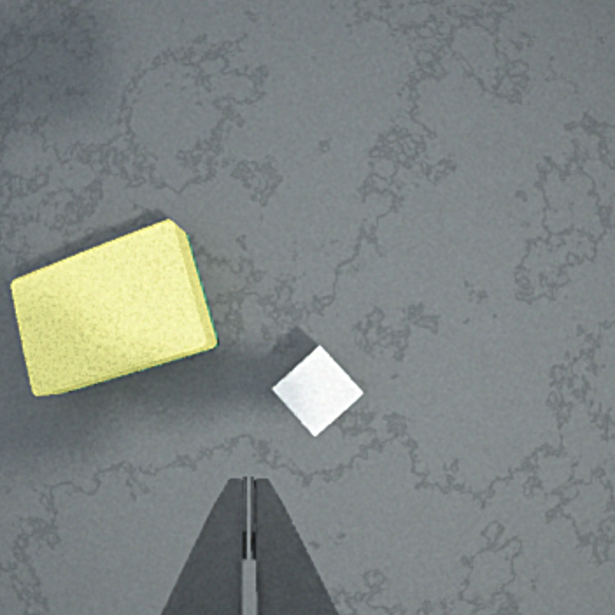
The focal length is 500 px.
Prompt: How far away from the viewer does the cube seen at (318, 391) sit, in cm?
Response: 22.7 cm

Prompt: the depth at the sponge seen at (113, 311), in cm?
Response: 23.5 cm

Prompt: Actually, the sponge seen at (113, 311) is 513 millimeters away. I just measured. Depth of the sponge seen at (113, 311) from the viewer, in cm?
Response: 51.3 cm

